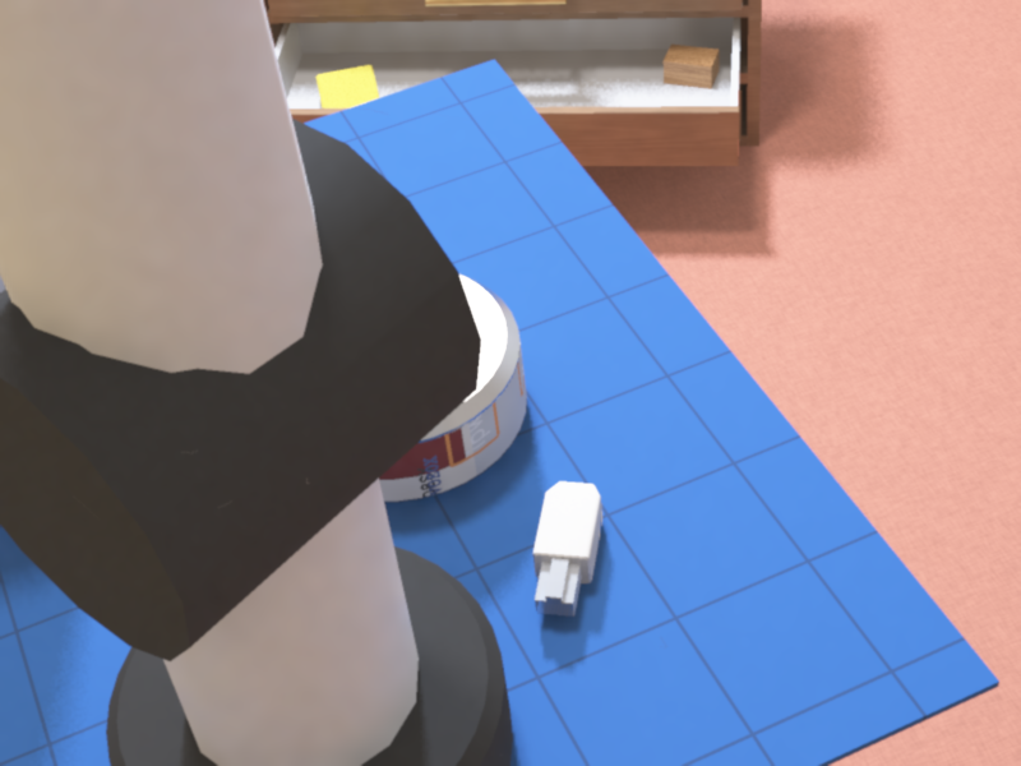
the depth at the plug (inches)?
Somewhere near 20.1 in.
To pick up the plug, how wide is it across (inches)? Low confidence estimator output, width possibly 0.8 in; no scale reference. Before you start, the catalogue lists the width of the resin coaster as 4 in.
The plug: about 0.7 in.
